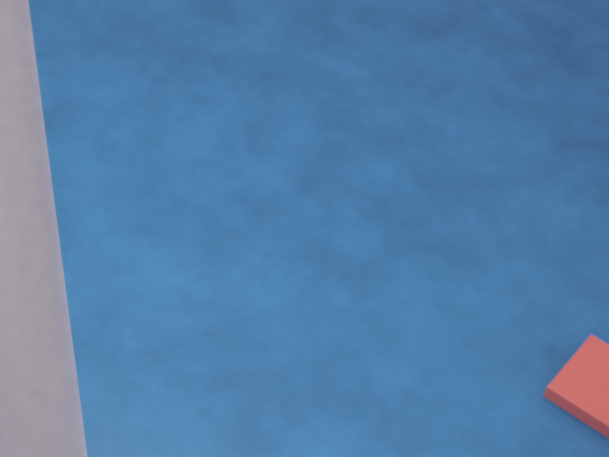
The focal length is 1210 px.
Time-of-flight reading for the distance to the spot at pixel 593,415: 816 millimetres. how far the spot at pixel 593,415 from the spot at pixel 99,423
It comes to 329 millimetres.

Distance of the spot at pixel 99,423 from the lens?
780 millimetres from the camera.

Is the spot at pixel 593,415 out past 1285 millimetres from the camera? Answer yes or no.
no

